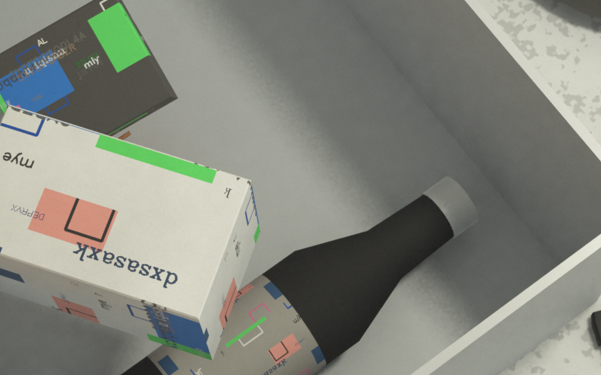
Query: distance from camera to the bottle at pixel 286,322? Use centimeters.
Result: I'd say 91.8 centimeters.
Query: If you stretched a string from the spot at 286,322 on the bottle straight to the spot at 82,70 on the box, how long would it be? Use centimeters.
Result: Looks like 16.8 centimeters.
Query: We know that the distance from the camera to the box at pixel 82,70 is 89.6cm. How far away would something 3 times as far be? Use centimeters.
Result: Going by the figure you gave, it's 268.8 centimeters.
